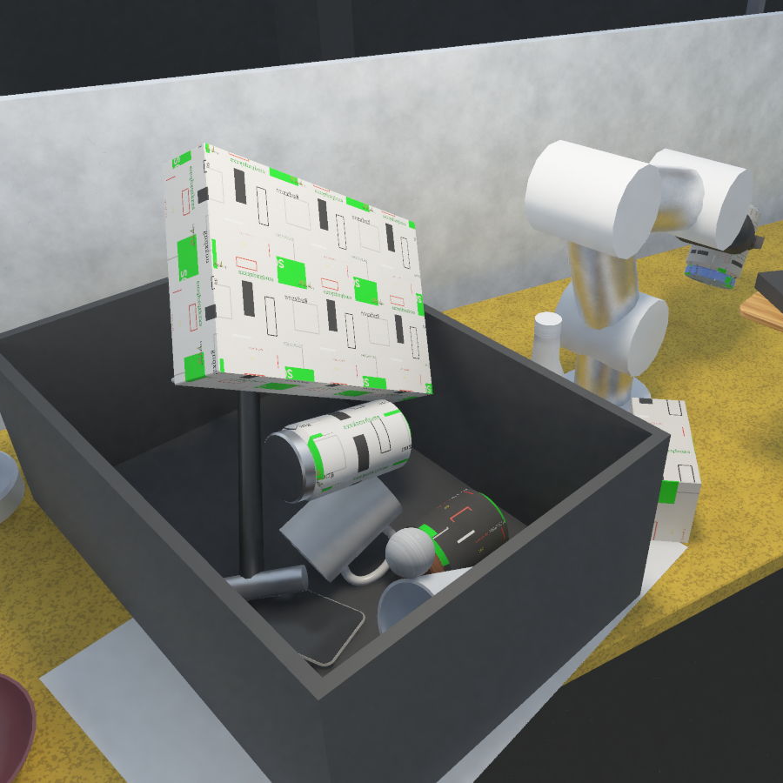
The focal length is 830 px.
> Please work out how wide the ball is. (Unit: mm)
41
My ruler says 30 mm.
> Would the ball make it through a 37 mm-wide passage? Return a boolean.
True
